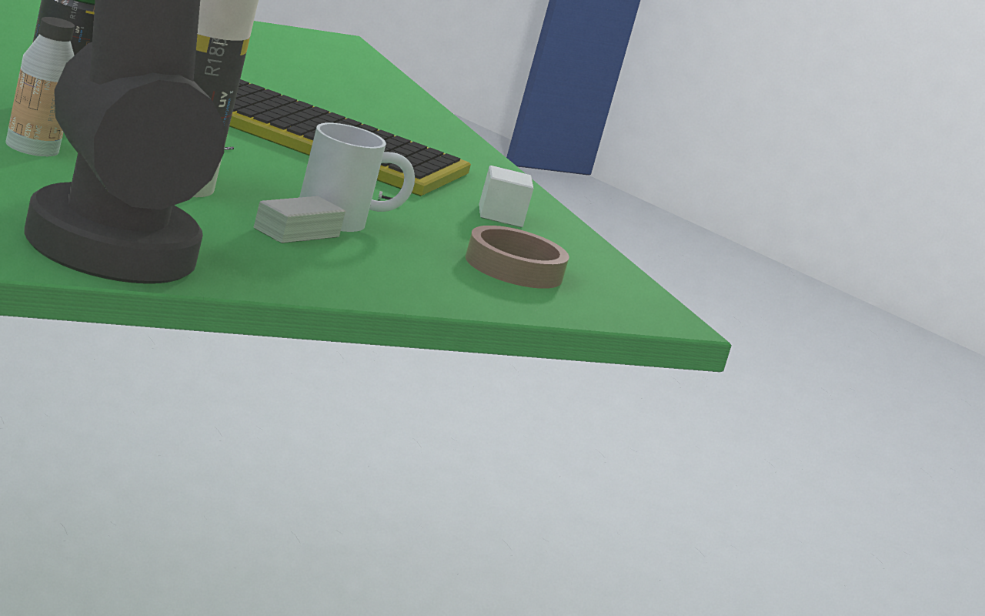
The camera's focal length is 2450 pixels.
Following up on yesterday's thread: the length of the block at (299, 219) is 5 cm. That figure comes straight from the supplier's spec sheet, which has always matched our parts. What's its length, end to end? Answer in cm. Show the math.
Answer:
Physical size = 5.0 cm (given)
No estimate is needed, so the answer is 5.0 cm.
